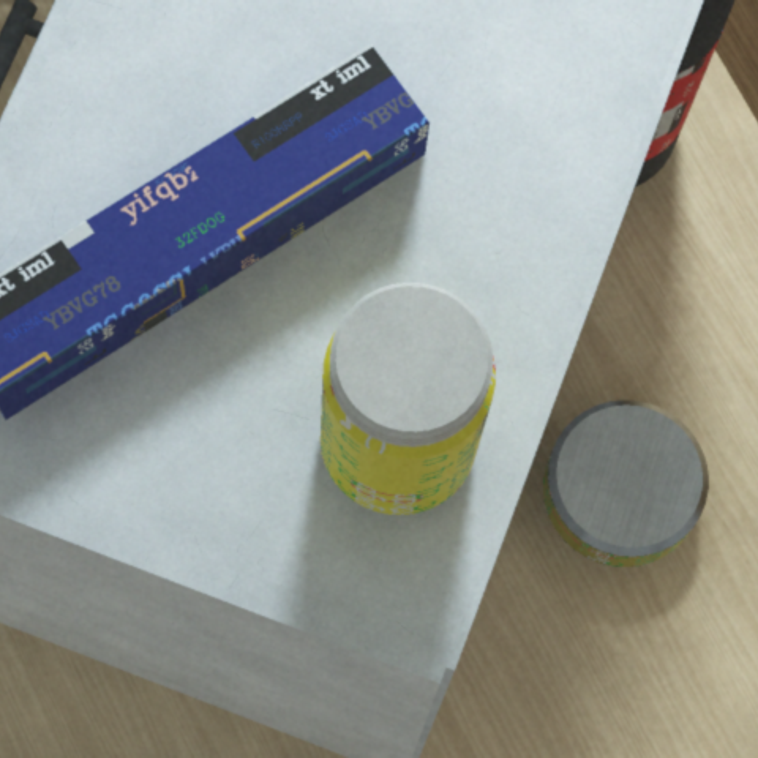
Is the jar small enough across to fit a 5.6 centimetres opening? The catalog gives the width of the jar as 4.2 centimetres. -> Yes
